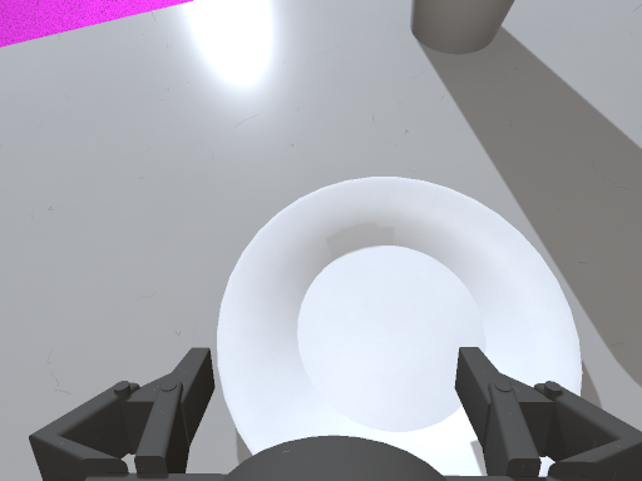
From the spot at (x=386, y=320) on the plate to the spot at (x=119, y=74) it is 24 cm.
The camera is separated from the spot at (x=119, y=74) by 26 cm.
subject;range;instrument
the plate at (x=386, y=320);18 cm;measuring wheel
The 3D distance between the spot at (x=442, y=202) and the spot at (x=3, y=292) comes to 23 cm.
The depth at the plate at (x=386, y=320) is 18 cm.
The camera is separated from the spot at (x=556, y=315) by 17 cm.
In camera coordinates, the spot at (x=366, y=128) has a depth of 24 cm.
